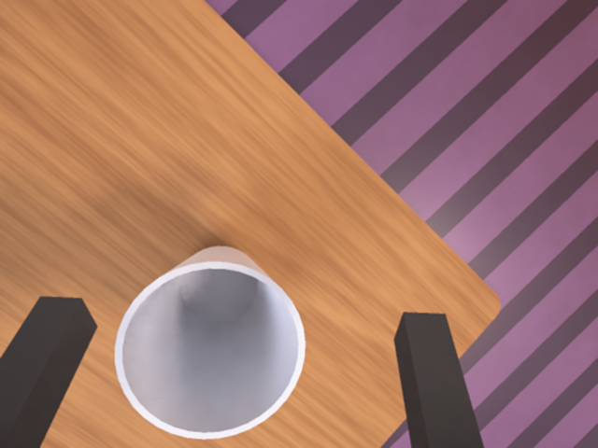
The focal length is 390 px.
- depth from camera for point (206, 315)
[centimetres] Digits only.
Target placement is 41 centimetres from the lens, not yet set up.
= 27.9
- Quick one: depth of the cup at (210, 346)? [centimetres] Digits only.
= 25.1
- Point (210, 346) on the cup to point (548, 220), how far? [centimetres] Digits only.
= 28.4
